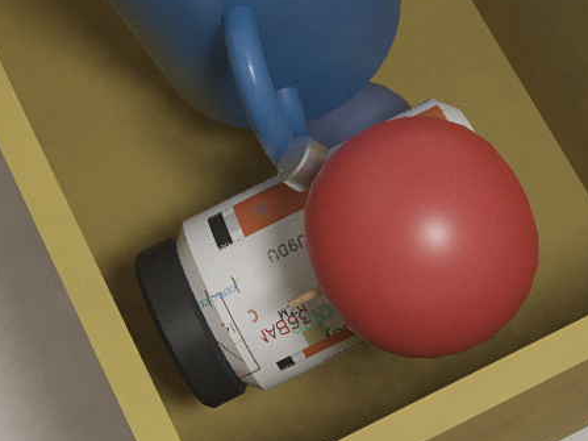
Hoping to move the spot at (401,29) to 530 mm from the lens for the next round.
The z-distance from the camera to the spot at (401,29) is 587 mm.
